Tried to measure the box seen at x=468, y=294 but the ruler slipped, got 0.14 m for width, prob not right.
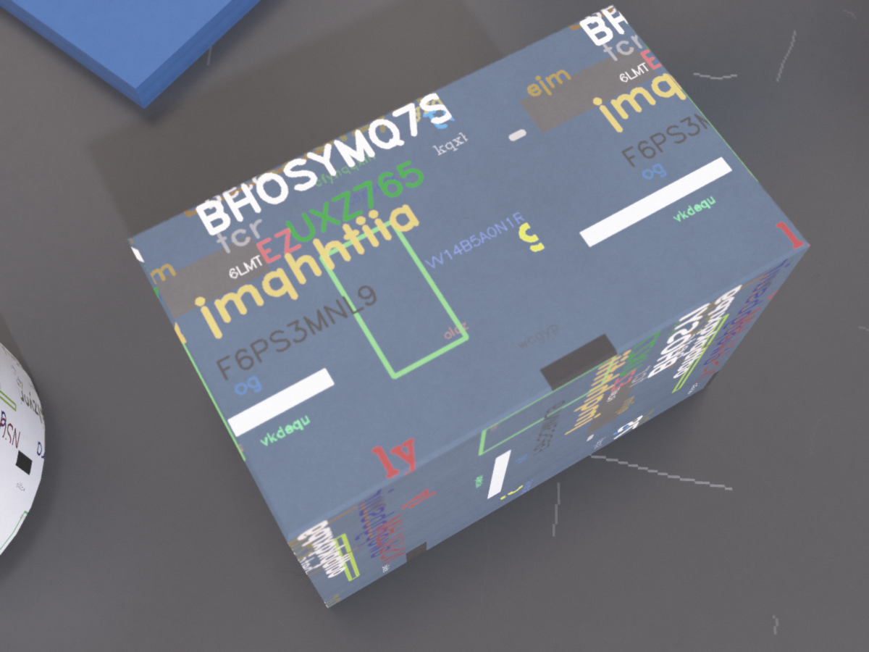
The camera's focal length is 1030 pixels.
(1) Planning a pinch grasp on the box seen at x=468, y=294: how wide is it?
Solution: Approx. 0.111 m.
